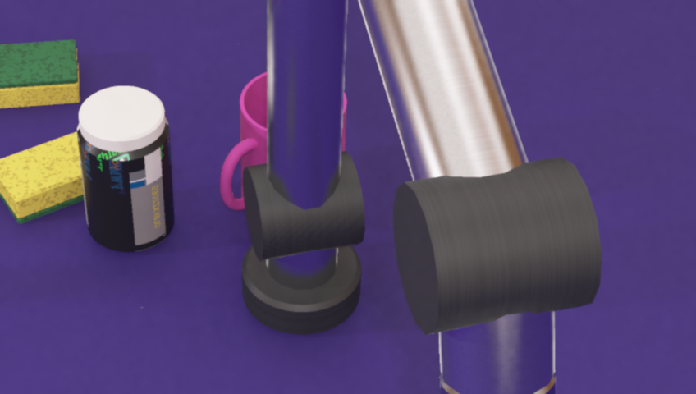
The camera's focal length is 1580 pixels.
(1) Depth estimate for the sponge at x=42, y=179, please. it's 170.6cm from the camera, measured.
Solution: The stated value is 170.6cm.
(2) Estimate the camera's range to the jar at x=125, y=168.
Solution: 159cm from the camera.
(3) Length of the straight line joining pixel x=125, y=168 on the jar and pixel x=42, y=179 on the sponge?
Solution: I get 15.8cm.
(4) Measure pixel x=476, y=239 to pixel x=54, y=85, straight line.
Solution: It comes to 102.1cm.
